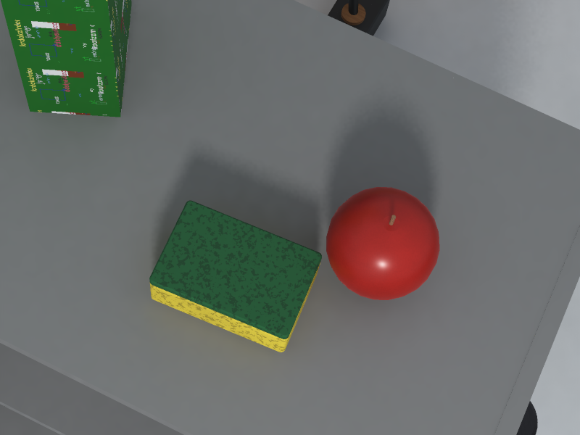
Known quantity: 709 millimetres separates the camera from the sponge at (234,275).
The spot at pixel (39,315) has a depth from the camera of 725 millimetres.
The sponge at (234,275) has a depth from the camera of 709 millimetres.
